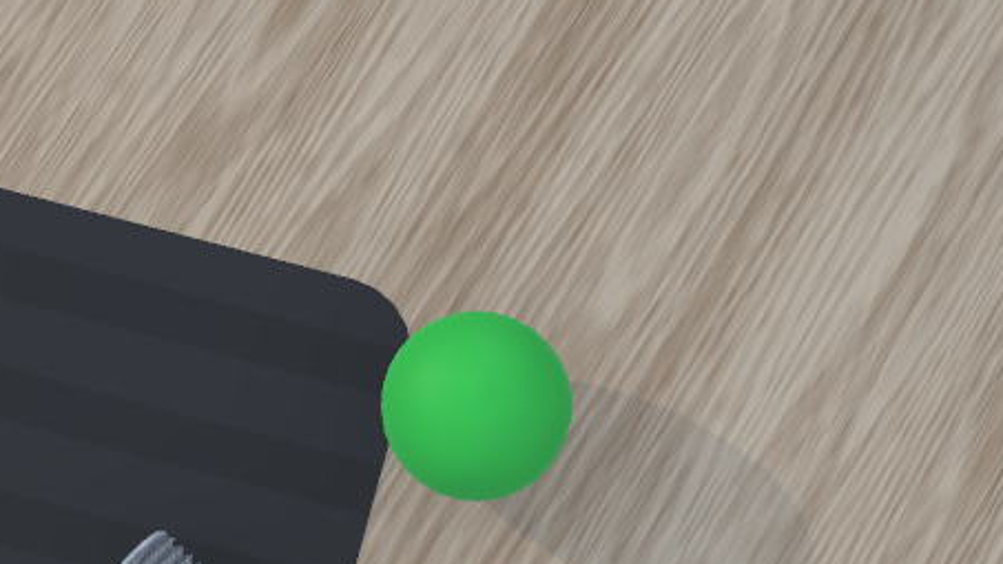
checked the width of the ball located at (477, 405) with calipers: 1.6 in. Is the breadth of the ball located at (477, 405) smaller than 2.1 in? Yes
